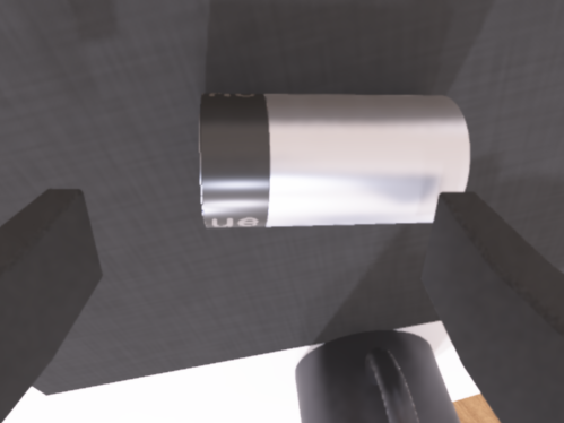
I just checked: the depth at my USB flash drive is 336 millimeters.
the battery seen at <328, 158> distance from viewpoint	93 millimeters
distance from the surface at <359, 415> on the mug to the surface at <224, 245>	98 millimeters
